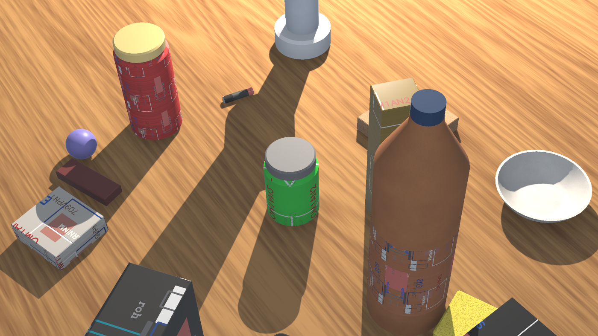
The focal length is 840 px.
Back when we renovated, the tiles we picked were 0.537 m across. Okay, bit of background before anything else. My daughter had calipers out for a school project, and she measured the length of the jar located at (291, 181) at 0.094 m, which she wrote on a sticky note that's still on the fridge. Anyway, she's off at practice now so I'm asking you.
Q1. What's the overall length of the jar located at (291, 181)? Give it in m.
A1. 0.094 m

